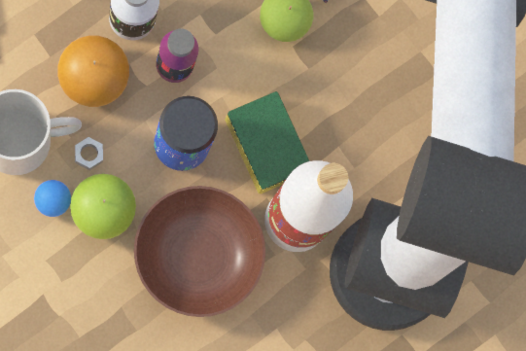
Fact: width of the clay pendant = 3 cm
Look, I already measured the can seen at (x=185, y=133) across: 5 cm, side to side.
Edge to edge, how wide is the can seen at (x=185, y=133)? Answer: 5 cm
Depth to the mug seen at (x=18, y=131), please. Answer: 173 cm
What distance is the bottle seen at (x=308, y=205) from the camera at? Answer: 156 cm
